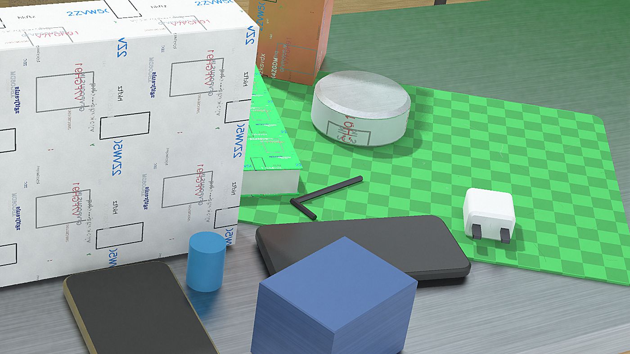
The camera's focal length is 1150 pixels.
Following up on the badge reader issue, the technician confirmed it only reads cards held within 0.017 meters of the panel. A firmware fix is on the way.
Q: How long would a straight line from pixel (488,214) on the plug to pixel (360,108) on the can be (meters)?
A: Approx. 0.159 meters
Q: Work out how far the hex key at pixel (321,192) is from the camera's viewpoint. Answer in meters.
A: Approx. 0.916 meters
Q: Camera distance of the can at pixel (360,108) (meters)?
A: Approx. 0.976 meters
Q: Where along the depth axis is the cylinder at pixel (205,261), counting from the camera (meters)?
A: Approx. 0.784 meters
